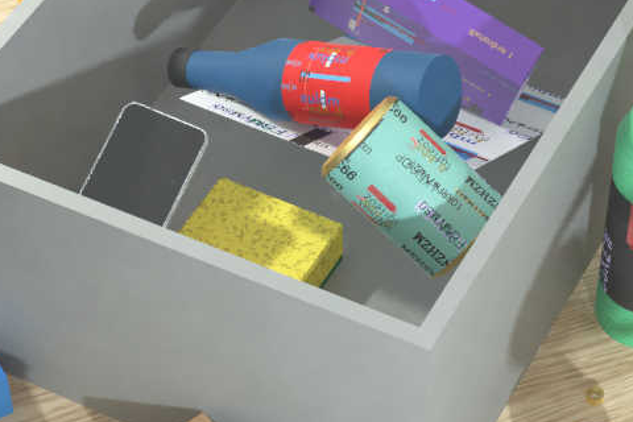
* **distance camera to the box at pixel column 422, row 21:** 1.67 meters
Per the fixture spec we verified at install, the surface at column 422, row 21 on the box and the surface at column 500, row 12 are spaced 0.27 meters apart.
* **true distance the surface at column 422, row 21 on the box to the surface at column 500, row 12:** 0.27 meters
